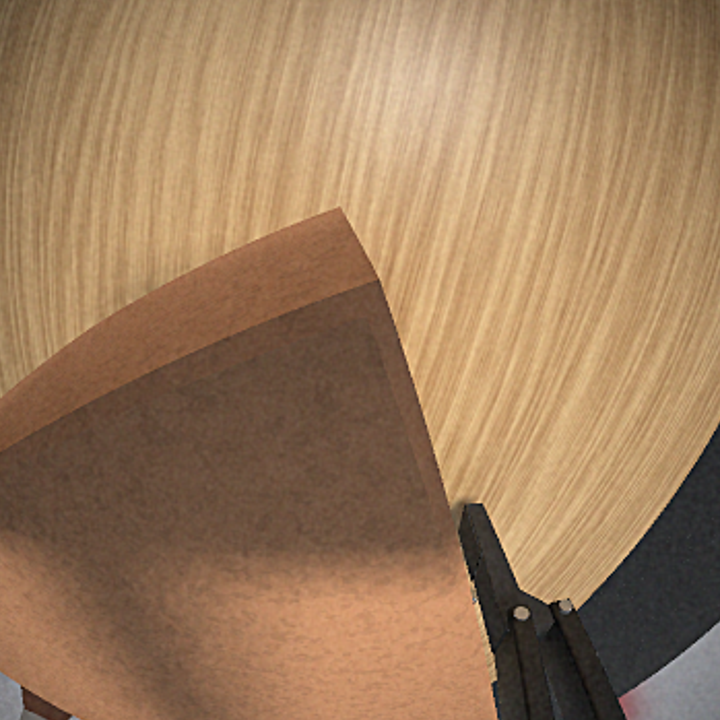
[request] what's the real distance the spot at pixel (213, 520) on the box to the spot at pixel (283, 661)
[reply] ~1.6 centimeters
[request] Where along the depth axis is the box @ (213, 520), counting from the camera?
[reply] ~1.6 centimeters
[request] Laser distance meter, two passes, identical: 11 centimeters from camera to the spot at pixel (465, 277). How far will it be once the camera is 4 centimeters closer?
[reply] 7 centimeters
